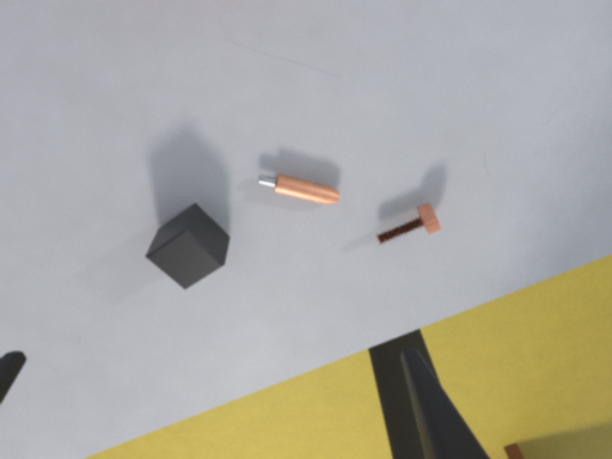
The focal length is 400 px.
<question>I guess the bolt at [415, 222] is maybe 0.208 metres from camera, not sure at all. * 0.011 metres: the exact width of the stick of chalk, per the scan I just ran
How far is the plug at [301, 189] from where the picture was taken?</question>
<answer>0.241 metres.</answer>
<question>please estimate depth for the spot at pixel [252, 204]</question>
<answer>0.258 metres.</answer>
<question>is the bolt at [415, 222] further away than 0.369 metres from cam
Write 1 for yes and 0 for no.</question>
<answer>0</answer>
